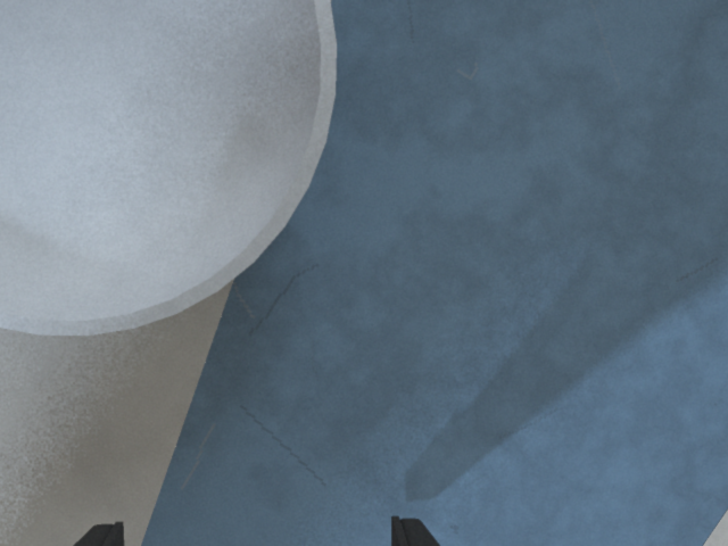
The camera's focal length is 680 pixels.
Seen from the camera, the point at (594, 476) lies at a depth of 170mm.
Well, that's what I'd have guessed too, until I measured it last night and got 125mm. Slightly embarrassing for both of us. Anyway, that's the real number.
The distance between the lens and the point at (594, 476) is 125mm.
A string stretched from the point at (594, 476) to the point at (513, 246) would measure 45mm.
